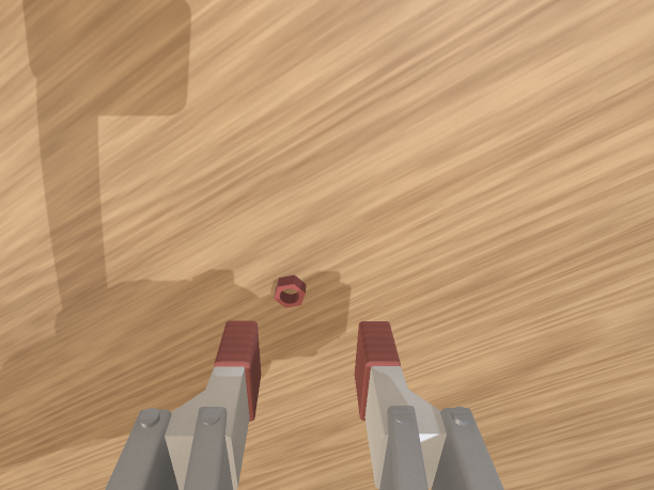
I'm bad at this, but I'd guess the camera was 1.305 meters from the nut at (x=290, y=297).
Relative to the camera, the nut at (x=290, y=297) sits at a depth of 0.181 meters.
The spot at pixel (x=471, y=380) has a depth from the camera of 0.219 meters.
